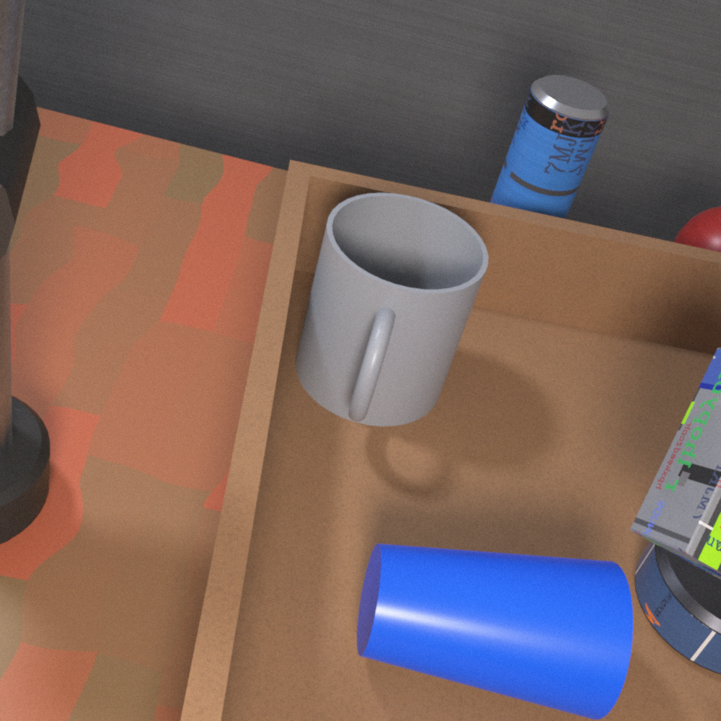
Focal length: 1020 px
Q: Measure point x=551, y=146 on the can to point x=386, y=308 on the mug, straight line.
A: Somewhere around 20.3cm.
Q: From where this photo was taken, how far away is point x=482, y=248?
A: 55.7cm from the camera.
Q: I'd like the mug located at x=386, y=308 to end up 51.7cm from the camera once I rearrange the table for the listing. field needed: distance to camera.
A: It's about 52.1cm away.
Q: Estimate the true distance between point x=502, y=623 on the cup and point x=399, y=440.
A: Roughly 16.7cm.
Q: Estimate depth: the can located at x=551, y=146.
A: 65.1cm from the camera.
